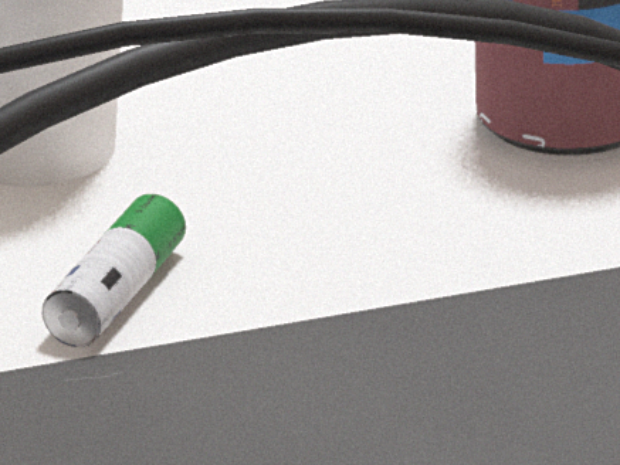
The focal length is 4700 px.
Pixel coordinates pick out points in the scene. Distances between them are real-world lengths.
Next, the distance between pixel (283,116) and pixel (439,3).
49.6 cm.

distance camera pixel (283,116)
165.9 cm.

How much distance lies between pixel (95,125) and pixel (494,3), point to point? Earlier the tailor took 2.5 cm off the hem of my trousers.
45.8 cm.

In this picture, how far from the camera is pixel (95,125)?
161.7 cm.

